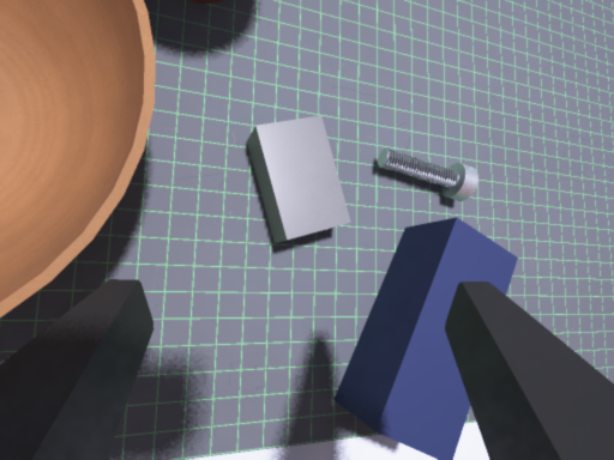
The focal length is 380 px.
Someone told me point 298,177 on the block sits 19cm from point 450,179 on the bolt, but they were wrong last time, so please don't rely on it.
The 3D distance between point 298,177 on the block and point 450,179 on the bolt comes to 9cm.
